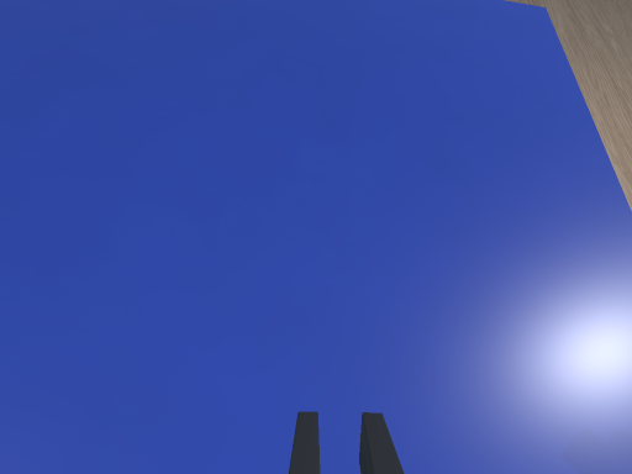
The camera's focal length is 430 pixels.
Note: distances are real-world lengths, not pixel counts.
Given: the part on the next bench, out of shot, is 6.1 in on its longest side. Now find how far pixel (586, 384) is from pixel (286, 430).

7.1 in

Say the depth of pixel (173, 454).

8.4 in

